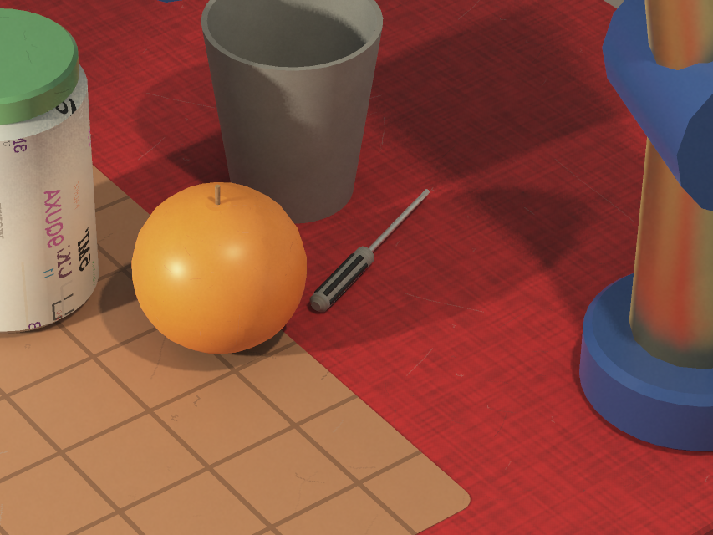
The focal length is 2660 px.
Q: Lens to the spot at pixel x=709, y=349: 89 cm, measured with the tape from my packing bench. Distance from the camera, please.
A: 89 cm
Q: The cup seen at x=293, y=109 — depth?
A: Approximately 95.7 cm
